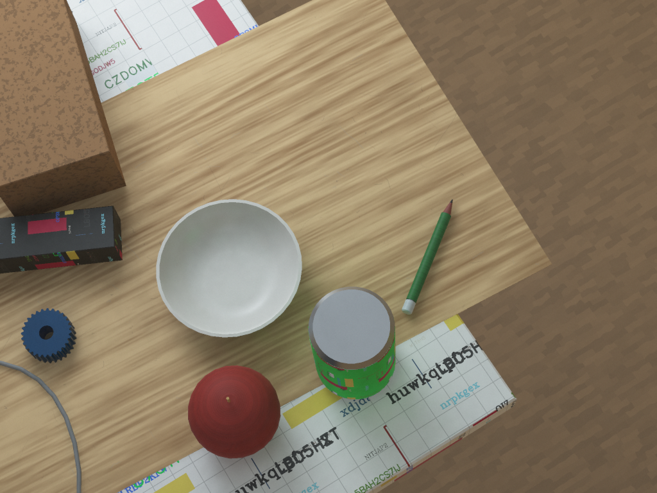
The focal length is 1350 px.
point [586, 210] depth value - 205 cm
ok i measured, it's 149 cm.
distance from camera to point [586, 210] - 149 cm
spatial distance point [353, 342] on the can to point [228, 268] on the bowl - 14 cm
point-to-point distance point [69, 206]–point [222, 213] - 11 cm
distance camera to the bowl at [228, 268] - 93 cm
